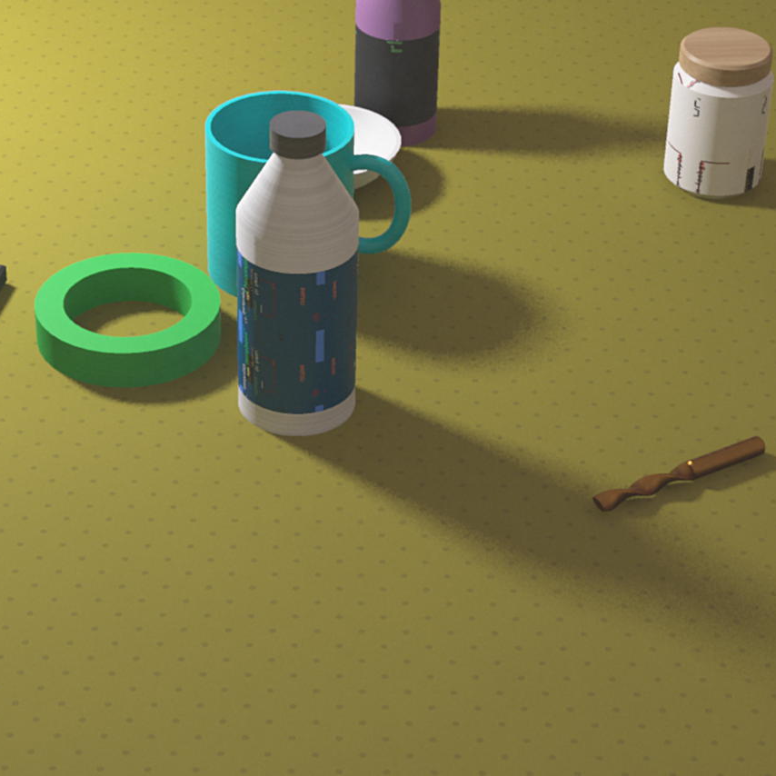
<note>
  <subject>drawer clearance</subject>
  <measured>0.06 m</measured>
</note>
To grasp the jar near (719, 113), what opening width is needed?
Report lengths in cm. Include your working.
Distance ≈ 155.4 cm
Opposite edges: (671, 107), (768, 118)
Size in pixels = √((768 − 671)² + (118 − 107)²) = 98 px
Focal length ≈ 2420 px
True size = distance × size in pixels ÷ focal length = 155.4 × 98 ÷ 2420 = 6.3 cm
